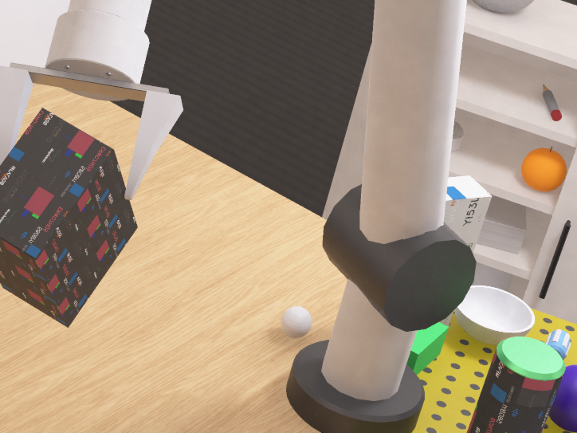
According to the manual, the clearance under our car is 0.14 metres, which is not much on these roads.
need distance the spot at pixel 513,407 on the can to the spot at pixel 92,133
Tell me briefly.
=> 0.67 metres or so.
